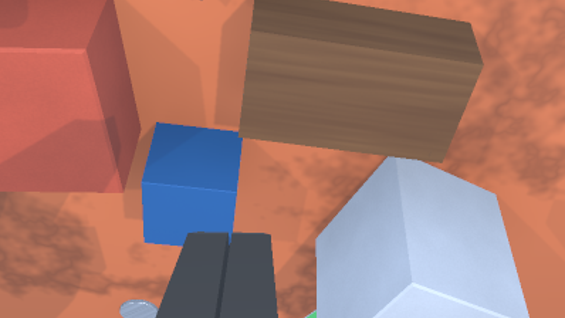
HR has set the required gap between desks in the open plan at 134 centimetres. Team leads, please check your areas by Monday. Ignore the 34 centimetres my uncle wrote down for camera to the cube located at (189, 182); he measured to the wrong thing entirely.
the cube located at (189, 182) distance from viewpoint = 23 centimetres
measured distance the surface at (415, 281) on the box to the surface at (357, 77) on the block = 7 centimetres
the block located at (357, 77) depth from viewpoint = 20 centimetres
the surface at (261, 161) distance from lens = 26 centimetres
